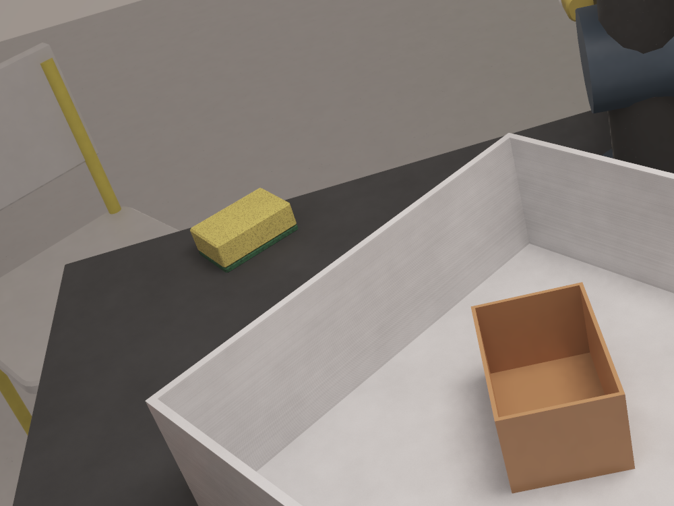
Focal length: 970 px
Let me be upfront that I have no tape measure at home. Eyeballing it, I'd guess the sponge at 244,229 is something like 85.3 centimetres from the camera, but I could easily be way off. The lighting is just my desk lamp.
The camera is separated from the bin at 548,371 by 76.9 centimetres.
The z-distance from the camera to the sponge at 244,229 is 102.1 centimetres.
